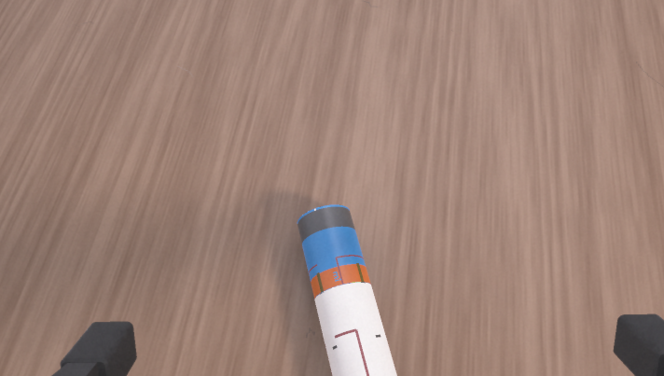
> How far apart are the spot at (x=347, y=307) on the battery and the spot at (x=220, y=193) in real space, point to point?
A straight line from the spot at (x=347, y=307) on the battery to the spot at (x=220, y=193) would be 79 mm long.
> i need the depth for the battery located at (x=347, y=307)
Measured from the camera, the battery located at (x=347, y=307) is 179 mm away.
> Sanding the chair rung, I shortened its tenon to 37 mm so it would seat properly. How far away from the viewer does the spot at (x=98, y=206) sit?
The distance between the lens and the spot at (x=98, y=206) is 224 mm.
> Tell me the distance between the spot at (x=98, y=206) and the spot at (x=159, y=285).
From the spot at (x=98, y=206) to the spot at (x=159, y=285) it is 47 mm.
